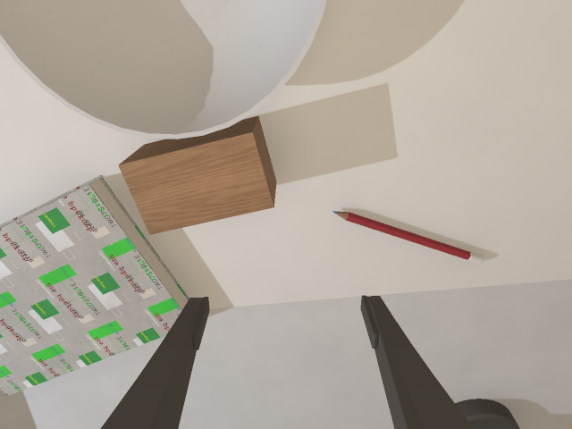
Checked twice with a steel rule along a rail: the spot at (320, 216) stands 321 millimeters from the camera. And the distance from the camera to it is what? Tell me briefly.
Using the given value, 321 millimeters.

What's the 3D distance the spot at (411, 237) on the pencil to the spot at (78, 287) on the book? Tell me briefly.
It comes to 283 millimeters.

